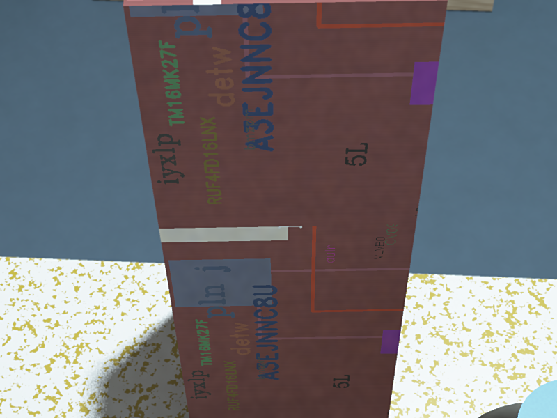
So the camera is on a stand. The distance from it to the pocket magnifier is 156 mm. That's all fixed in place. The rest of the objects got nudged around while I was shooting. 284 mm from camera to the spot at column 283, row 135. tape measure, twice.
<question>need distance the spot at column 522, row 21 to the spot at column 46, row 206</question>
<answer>1101 mm</answer>
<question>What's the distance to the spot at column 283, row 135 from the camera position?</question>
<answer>284 mm</answer>
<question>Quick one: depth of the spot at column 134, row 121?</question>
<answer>2072 mm</answer>
